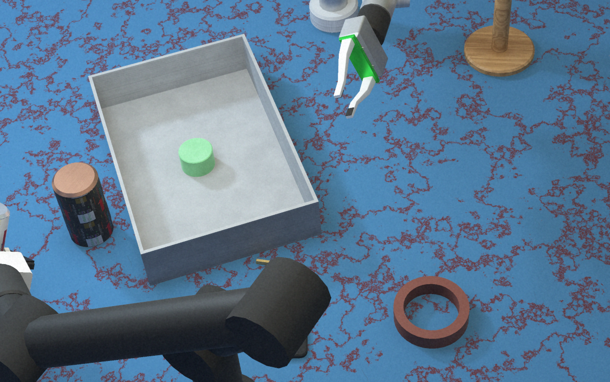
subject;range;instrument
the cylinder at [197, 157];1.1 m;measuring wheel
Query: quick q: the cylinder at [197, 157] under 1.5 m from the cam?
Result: yep
